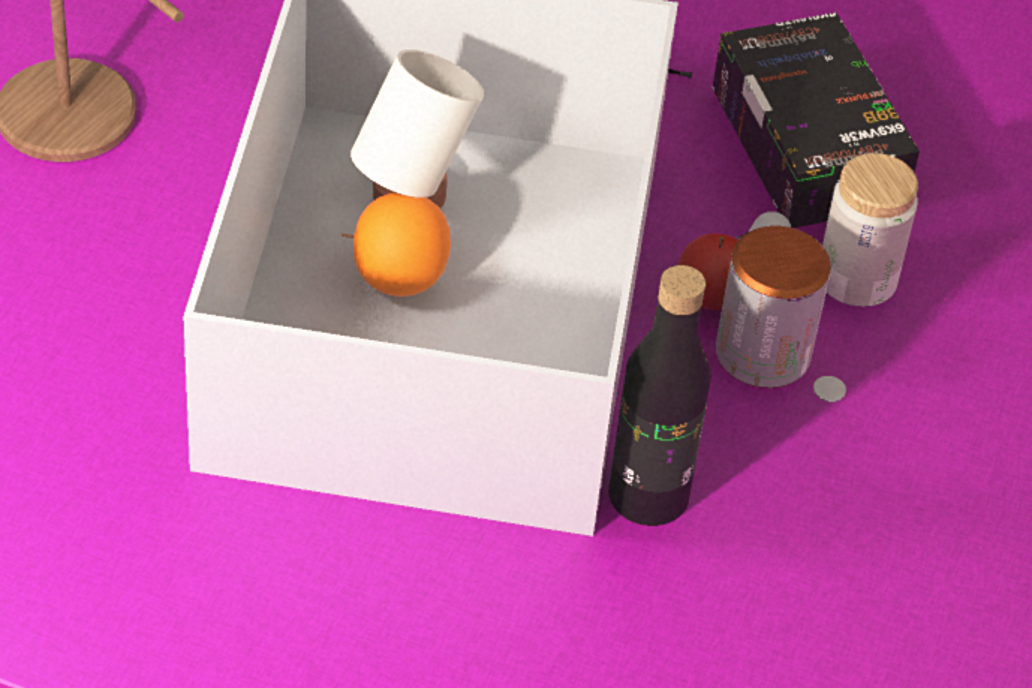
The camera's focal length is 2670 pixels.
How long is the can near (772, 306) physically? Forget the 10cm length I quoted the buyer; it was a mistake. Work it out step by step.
Depth ~ 201.9 cm
Edges: (759, 385), (787, 227)
Size in pixels = sqrt((787 - 759)**2 + (385 - 227)**2) = 160 px
Real size = depth * size in pixels / focal length = 201.9 * 160 / 2670 = 12.1 cm
